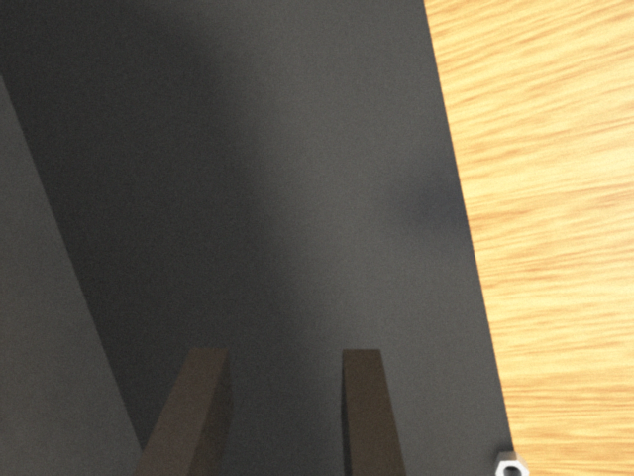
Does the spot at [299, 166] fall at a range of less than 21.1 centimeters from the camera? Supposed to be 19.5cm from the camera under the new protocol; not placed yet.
no
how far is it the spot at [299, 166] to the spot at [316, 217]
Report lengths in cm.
3.3 centimeters
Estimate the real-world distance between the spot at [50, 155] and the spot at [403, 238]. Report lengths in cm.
26.8 centimeters
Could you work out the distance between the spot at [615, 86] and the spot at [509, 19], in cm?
6 centimeters
